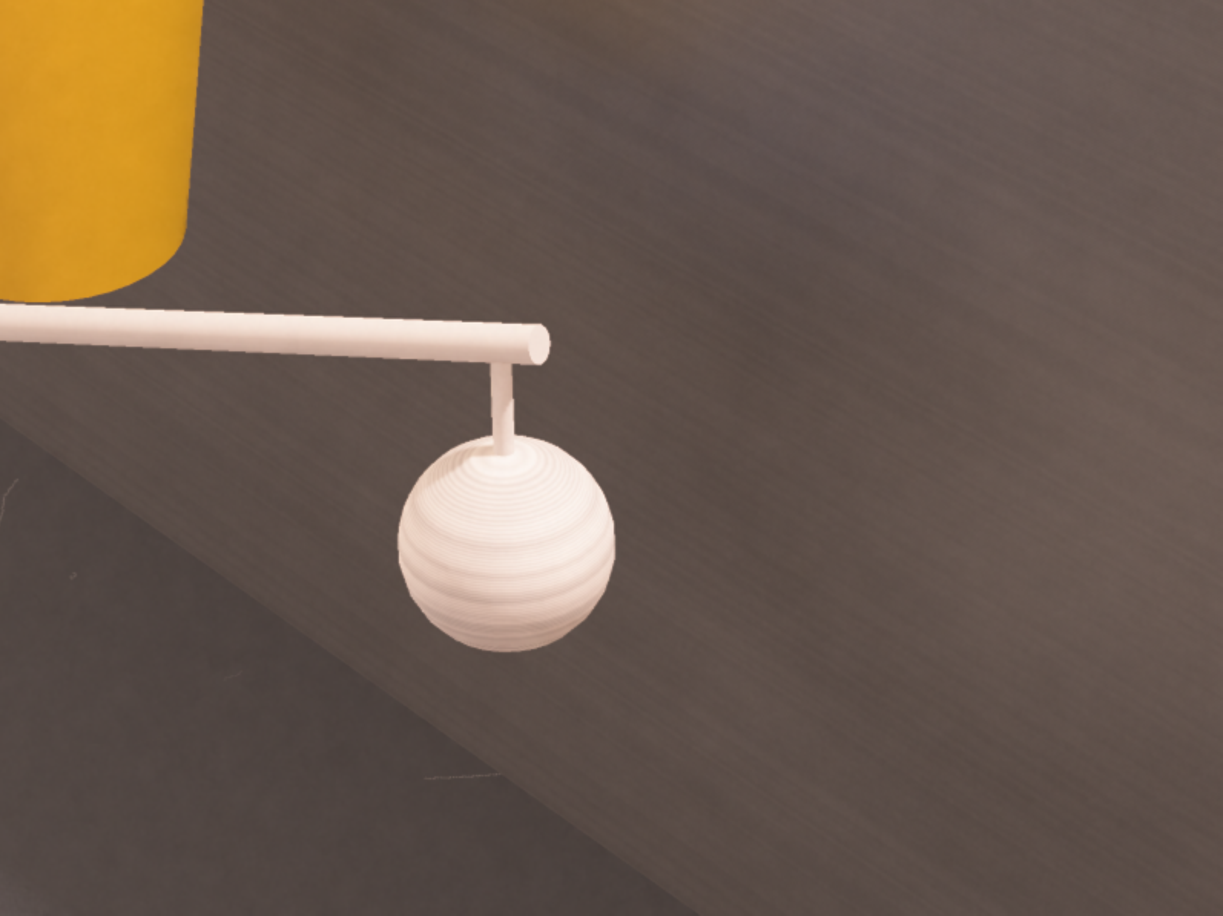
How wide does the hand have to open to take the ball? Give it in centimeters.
3.9 cm.

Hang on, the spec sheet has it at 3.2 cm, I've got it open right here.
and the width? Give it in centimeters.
3.2 cm.

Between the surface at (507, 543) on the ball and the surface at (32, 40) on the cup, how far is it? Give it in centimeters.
17.6 cm.

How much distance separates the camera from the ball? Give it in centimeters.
63.1 cm.

